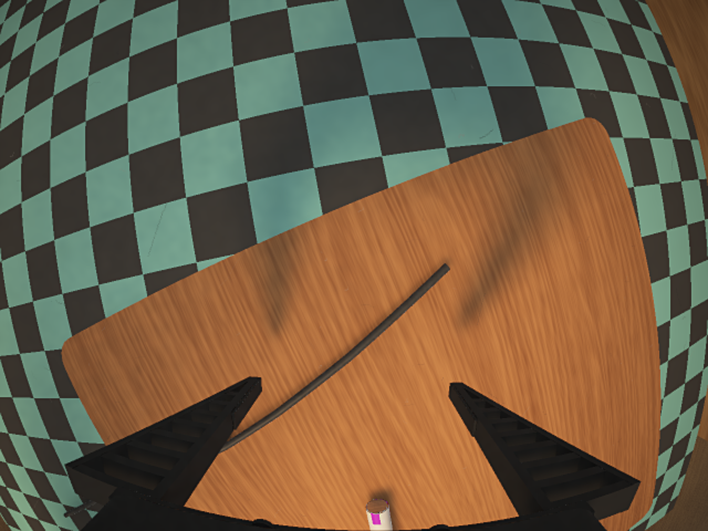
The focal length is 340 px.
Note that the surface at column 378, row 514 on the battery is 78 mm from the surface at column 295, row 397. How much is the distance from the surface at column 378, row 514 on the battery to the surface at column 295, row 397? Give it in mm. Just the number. 78
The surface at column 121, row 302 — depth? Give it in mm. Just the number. 144
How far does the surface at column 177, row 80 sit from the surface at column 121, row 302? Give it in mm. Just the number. 115
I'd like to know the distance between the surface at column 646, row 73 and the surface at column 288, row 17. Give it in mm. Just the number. 239
